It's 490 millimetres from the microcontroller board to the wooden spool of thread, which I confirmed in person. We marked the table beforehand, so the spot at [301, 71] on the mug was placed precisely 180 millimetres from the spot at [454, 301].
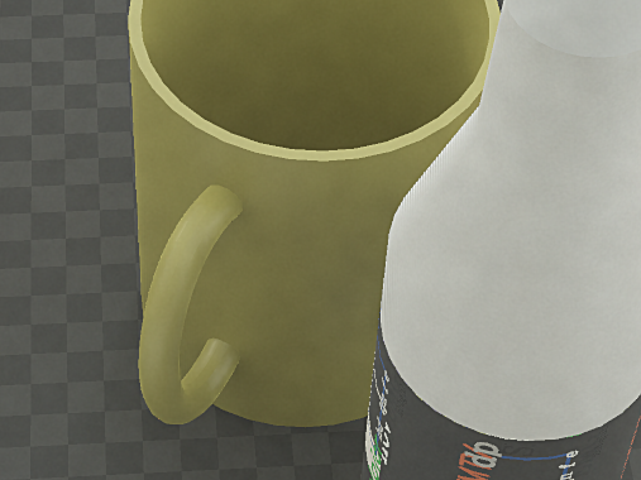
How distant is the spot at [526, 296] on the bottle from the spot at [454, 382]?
Approx. 29 millimetres.
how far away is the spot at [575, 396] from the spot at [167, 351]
Approx. 110 millimetres.
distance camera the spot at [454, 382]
Approx. 395 millimetres.
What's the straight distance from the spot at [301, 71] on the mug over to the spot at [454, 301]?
180 millimetres.
